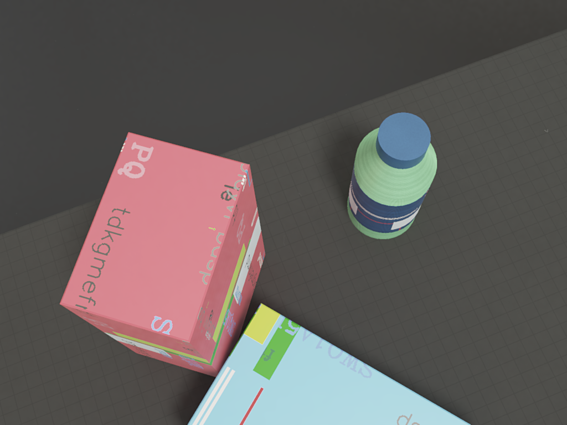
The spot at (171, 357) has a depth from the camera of 442 mm.
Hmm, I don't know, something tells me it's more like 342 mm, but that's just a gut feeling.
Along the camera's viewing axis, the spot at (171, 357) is 442 mm out.
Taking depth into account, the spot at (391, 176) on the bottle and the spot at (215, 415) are 174 mm apart.
